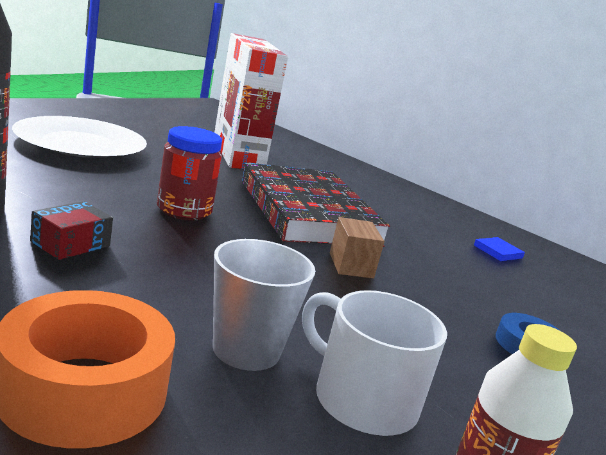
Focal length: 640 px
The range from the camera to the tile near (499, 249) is 87.7 centimeters.
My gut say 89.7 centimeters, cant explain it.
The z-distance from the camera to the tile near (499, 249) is 87.7 centimeters.
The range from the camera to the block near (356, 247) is 70.5 centimeters.
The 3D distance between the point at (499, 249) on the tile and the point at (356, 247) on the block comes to 27.3 centimeters.
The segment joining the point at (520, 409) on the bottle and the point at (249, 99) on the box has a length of 68.3 centimeters.
